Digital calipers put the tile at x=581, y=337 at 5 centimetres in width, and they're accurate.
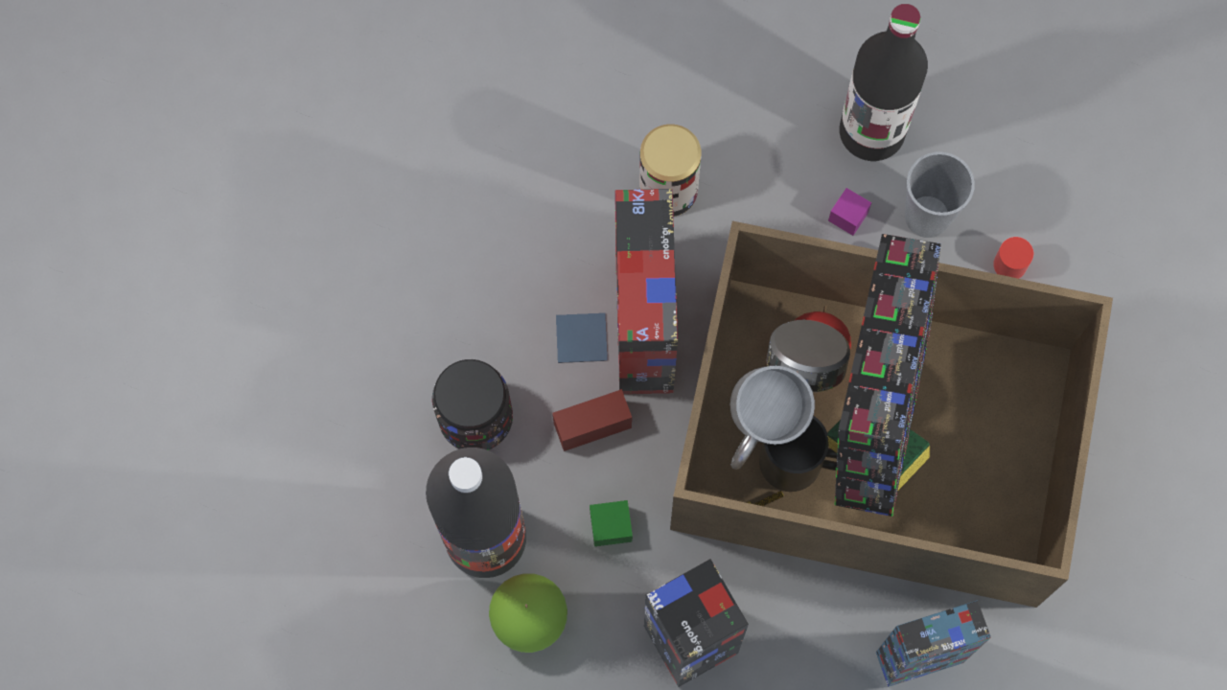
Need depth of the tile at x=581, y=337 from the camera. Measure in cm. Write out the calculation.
Real size = 5.0 cm (your figure)
Edges: (557, 339), (606, 336)
Size in the image = sqrt((606 - 557)^2 + (339 - 336)^2) = 49 px
Focal length: about 2150 px
Depth = focal length * real size / size in the image = 2150 * 5.0 / 49 = 219.4 cm
